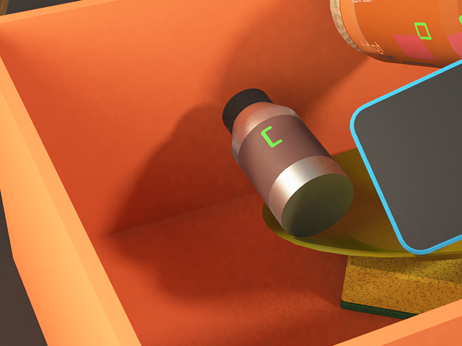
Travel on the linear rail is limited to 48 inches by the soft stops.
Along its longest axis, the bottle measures 3.7 inches.
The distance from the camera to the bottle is 18.4 inches.
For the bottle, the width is 1.6 inches.
